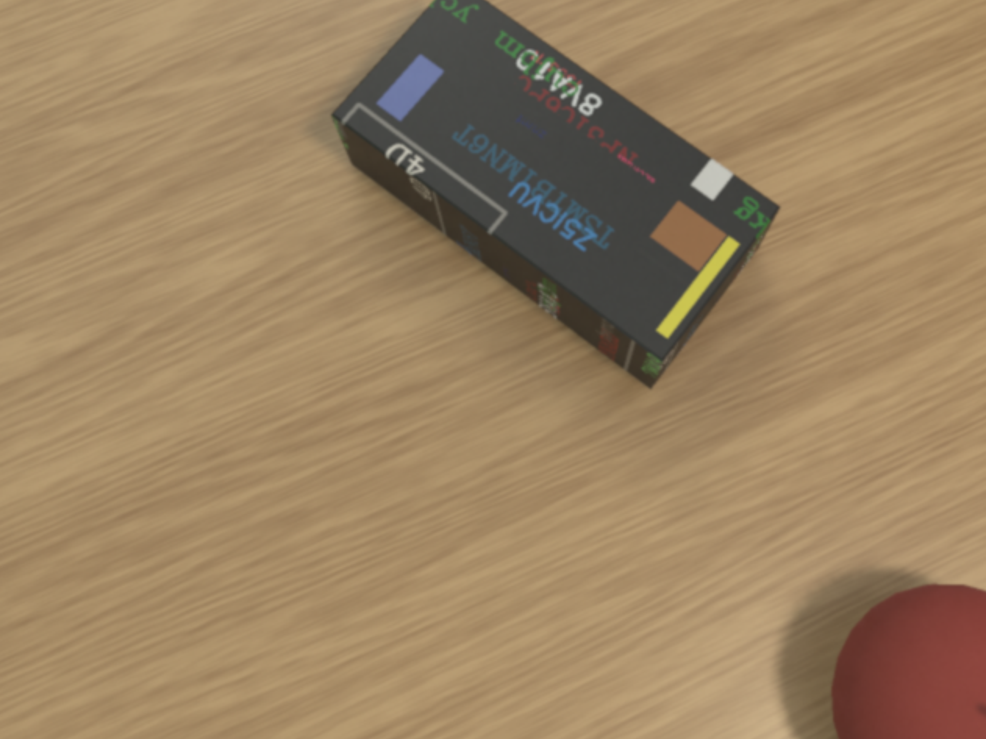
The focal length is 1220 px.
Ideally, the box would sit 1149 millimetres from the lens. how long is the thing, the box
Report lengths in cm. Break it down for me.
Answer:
Depth ≈ 39.7 cm
Edges: (388, 51), (717, 299)
Size in pixels = √((717 − 388)² + (299 − 51)²) = 412 px
Real size = depth × size in pixels / focal length = 39.7 × 412 / 1220 = 13.4 cm
